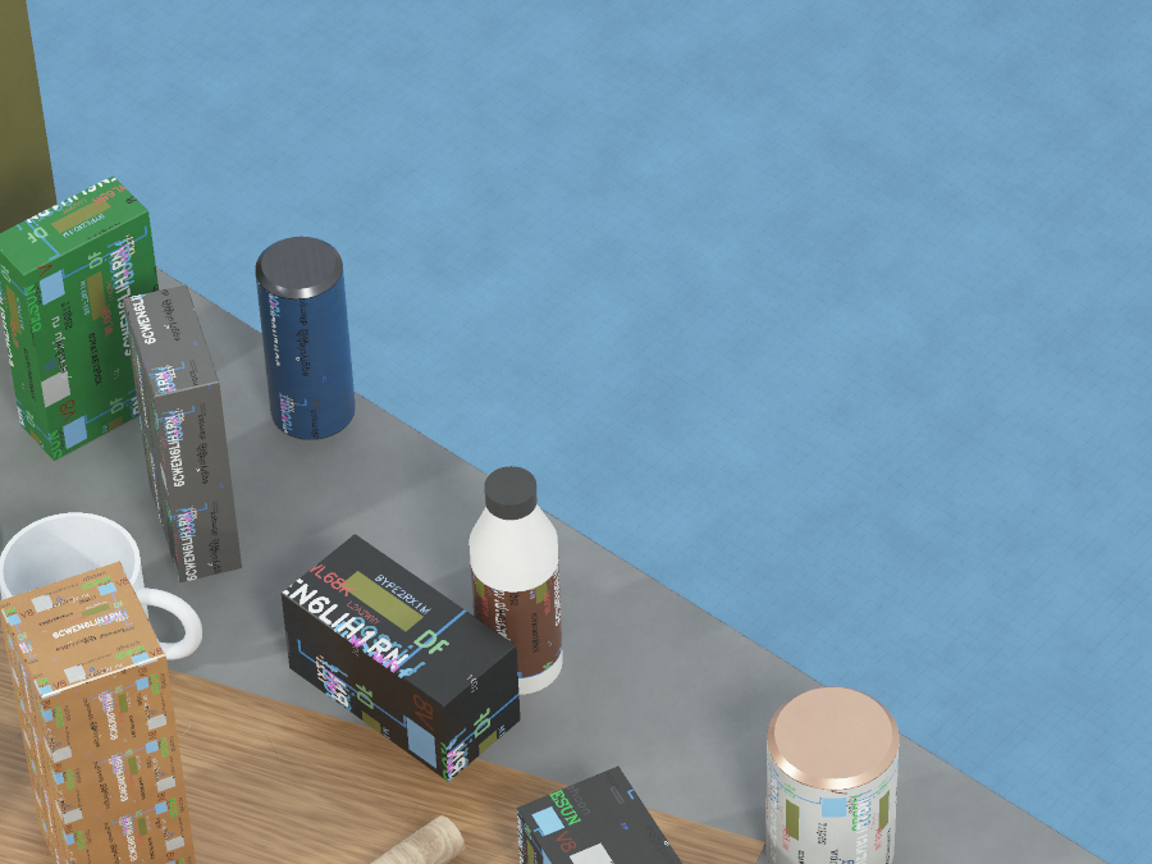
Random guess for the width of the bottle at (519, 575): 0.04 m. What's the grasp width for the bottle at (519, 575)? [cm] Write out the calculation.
Distance ≈ 263.1 cm
Edges: (472, 582), (558, 578)
Size in pixels = sqrt((558 - 472)^2 + (582 - 578)^2) = 86 px
Focal length ≈ 4540 px
Physical size = distance * size in pixels / focal length = 263.1 * 86 / 4540 = 5.0 cm
